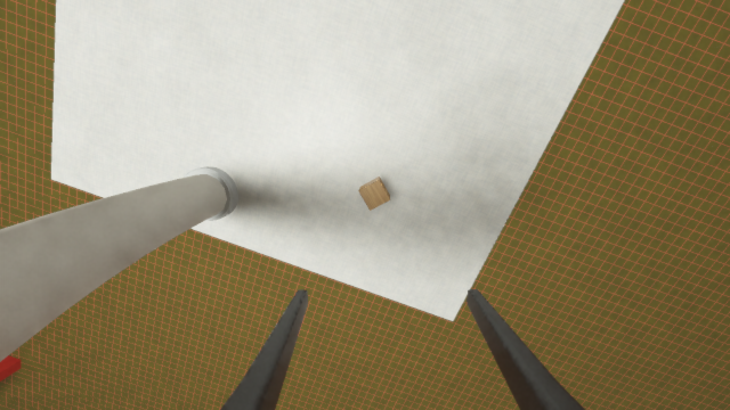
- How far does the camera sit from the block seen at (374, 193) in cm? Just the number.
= 40.1
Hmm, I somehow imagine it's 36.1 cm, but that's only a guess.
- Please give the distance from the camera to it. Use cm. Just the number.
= 40.1
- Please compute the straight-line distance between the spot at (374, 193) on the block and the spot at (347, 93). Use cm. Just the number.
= 15.5
